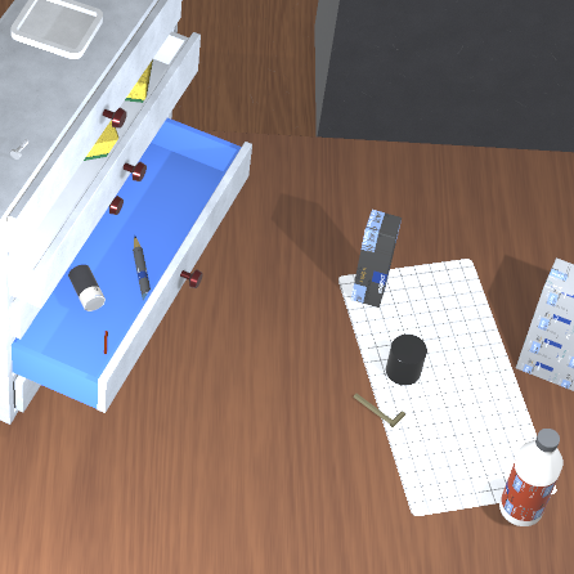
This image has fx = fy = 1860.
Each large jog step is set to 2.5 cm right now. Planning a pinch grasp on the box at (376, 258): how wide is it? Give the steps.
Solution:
Distance: about 272.7 cm
Endpoints: (360, 255), (390, 262)
Size in pixels = sqrt((390 - 360)^2 + (262 - 255)^2) = 31 px
Physical size = distance * size in pixels / focal length = 272.7 * 31 / 1860 = 4.5 cm
